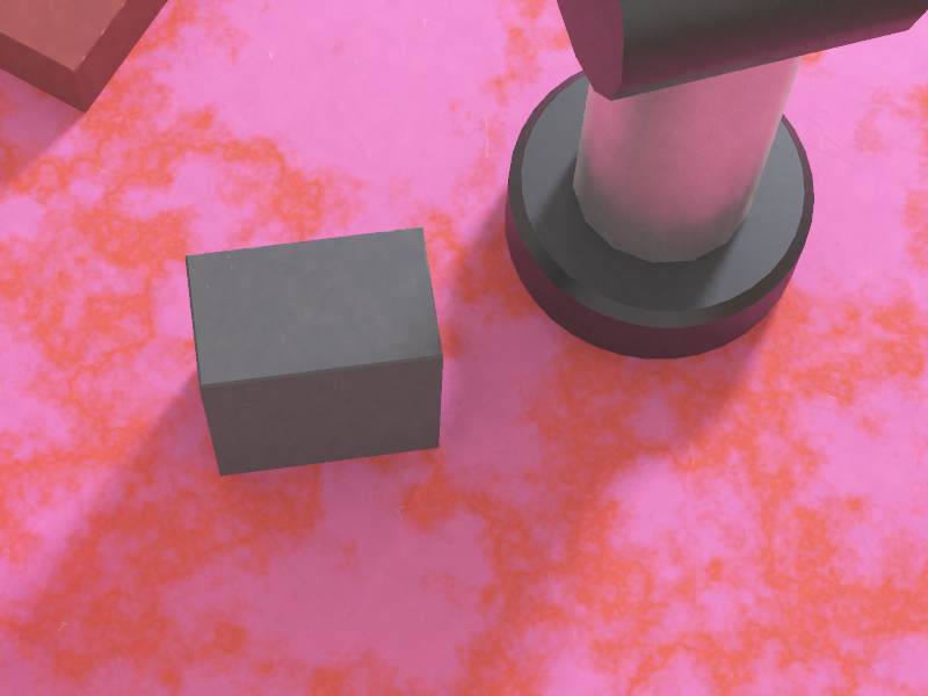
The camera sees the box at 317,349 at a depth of 62.5 cm.
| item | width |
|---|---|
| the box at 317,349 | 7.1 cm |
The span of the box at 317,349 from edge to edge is 7.1 cm.
